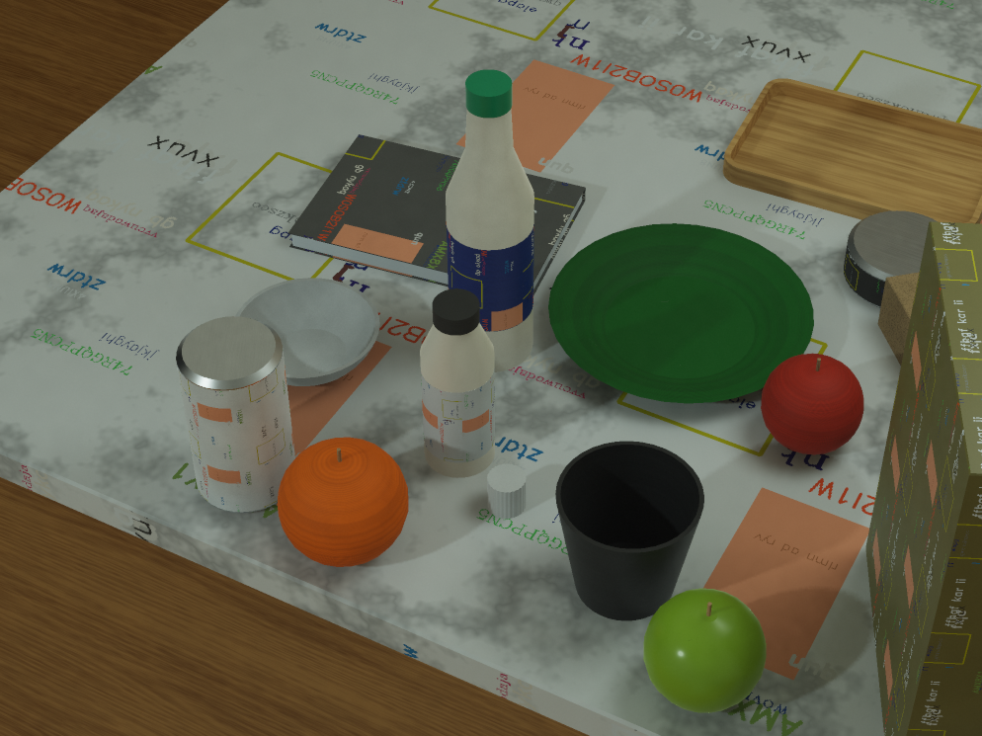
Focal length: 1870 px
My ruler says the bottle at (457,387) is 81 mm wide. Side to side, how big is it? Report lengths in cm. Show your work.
Real size ≈ 8.1 cm (from the question)
There's nothing to calculate: the width is 8.1 cm.
